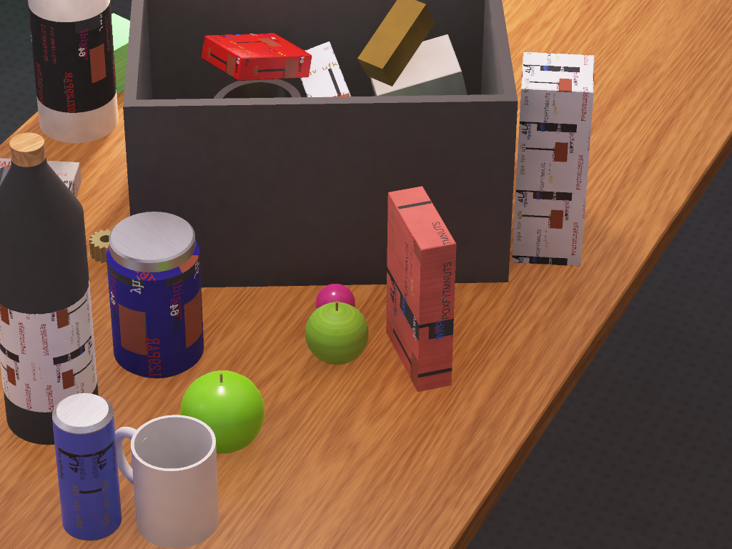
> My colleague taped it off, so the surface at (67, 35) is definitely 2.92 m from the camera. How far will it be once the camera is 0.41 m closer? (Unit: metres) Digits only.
2.51
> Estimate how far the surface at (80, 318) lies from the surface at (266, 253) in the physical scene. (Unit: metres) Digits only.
0.33
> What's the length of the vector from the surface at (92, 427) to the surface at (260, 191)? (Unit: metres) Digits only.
0.45
